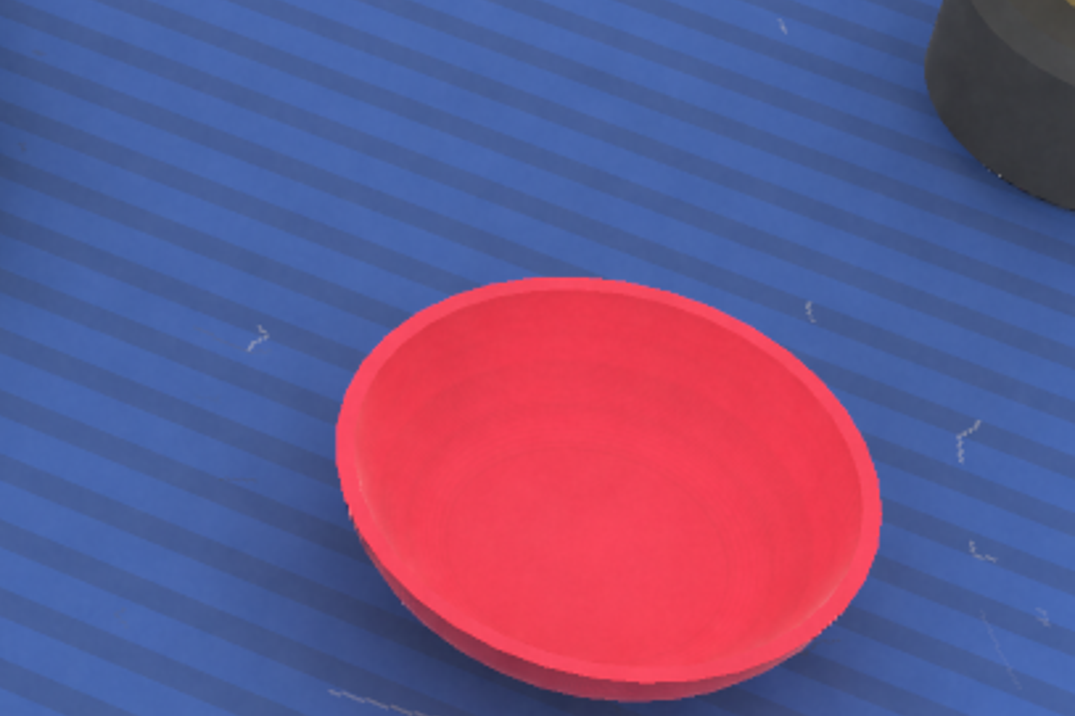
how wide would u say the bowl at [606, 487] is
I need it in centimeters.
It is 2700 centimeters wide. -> About 8.8 centimeters, going by the photo. Is 2700 centimeters a typo?
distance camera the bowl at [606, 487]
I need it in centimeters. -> 62.3 centimeters
